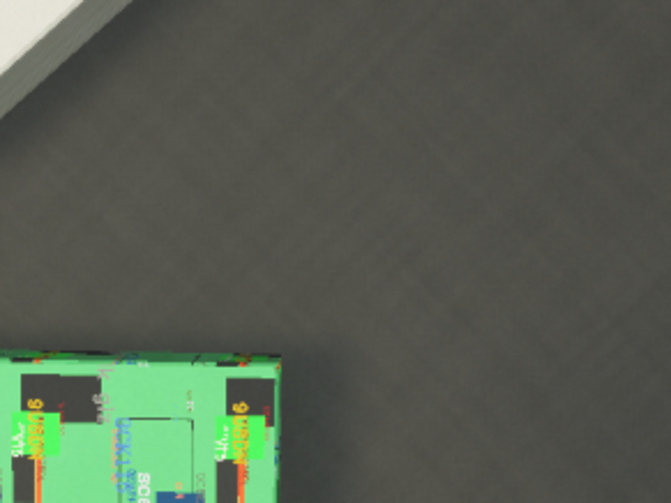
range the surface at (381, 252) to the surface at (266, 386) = 4.8 centimeters
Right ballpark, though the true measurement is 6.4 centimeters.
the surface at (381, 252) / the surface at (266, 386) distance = 6.4 centimeters
